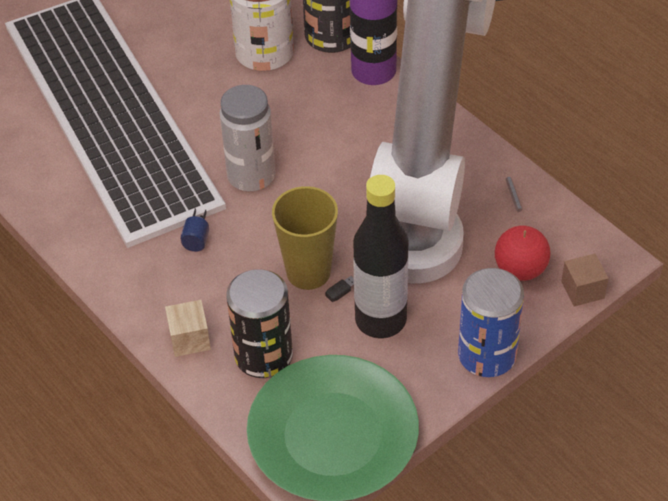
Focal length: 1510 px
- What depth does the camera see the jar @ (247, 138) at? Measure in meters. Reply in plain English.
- 1.78 m or so.
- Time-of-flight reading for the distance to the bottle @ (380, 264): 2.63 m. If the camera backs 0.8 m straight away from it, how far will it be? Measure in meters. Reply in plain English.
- That comes to 3.43 m.
